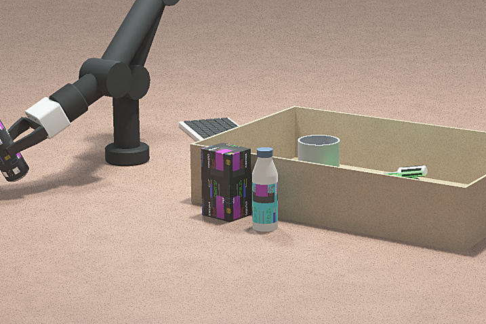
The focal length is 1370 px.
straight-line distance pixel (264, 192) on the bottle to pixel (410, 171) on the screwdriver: 0.4 m
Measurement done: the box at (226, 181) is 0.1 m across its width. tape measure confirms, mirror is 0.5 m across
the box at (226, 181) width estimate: 0.1 m
